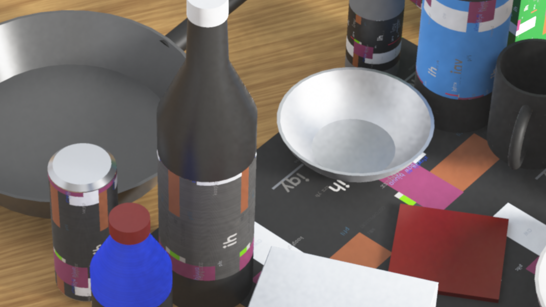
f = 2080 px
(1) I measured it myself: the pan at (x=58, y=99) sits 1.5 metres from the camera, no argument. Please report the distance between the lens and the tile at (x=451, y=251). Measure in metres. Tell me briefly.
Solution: The camera is separated from the tile at (x=451, y=251) by 1.4 metres.
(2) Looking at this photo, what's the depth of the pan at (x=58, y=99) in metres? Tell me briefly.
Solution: The distance between the lens and the pan at (x=58, y=99) is 1.5 metres.
